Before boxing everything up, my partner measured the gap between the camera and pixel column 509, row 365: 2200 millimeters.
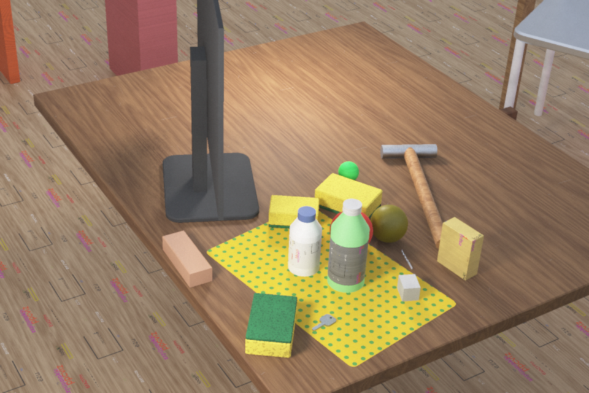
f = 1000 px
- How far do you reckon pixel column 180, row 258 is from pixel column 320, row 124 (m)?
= 0.51
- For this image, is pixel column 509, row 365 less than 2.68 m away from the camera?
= yes
